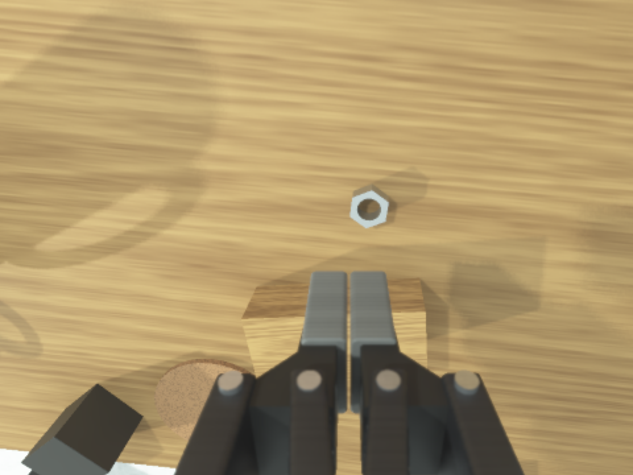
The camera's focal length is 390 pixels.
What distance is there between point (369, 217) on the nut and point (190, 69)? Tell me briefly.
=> approx 12 centimetres
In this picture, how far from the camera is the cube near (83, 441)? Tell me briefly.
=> Maybe 28 centimetres.
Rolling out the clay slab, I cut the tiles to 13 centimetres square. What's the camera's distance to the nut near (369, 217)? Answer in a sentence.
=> It's roughly 21 centimetres from the lens.
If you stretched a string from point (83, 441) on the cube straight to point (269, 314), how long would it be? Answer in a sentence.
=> My estimate is 17 centimetres.
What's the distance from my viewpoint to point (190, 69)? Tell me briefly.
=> Maybe 20 centimetres.
